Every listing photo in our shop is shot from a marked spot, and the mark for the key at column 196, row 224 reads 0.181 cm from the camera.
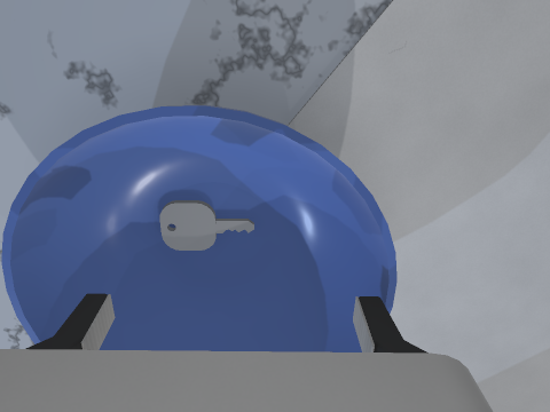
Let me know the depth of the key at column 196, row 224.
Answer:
That 0.181 cm doesn't fit this picture. I'd estimate 0.181 meters.
